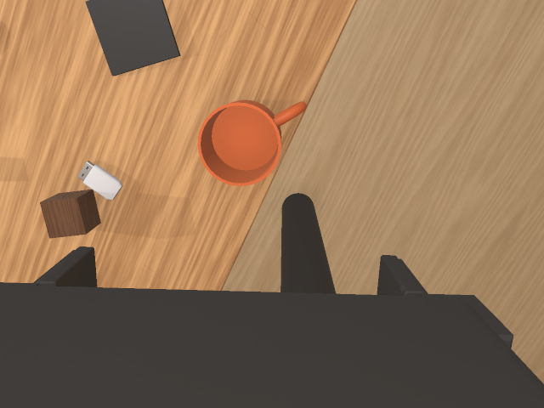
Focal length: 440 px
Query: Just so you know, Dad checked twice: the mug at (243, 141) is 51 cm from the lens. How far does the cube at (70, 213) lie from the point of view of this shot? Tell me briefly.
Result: The camera is 49.7 cm from the cube at (70, 213).
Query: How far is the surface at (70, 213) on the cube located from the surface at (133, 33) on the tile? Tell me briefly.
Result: It comes to 21.2 cm.
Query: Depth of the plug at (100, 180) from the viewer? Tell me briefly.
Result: It's 52.1 cm away.
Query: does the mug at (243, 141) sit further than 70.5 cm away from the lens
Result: no
